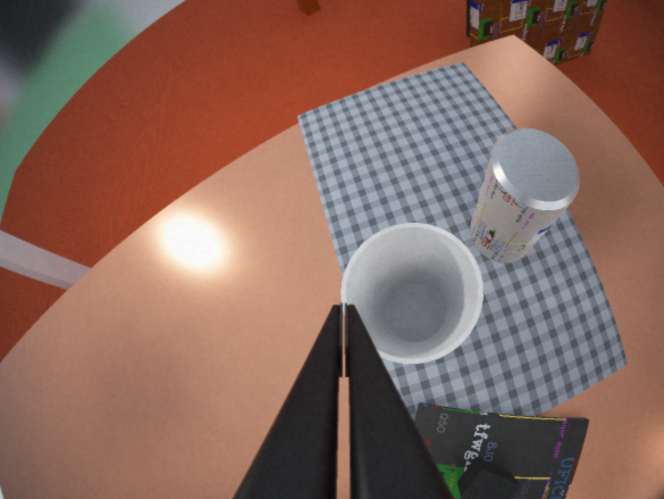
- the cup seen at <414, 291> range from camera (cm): 27.7
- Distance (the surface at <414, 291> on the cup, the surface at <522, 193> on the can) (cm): 14.3
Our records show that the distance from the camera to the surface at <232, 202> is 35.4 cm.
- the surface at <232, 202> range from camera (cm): 35.4
